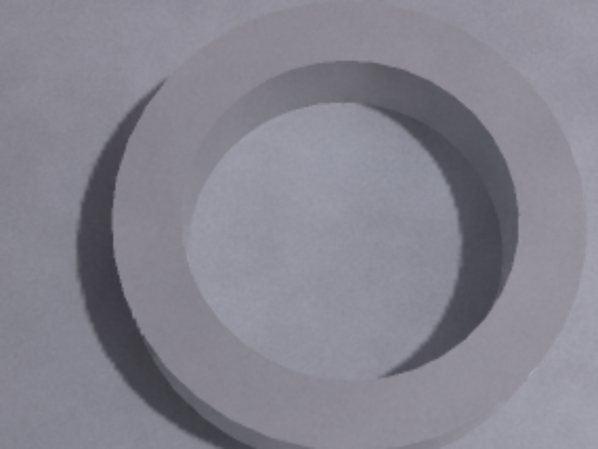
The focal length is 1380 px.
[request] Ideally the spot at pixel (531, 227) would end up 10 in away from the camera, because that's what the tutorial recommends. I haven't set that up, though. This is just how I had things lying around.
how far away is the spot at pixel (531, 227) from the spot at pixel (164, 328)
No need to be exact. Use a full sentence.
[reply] A straight line from the spot at pixel (164, 328) to the spot at pixel (531, 227) would be 3 in long.
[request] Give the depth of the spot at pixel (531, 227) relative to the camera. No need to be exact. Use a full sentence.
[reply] The spot at pixel (531, 227) is at a depth of 12 in.
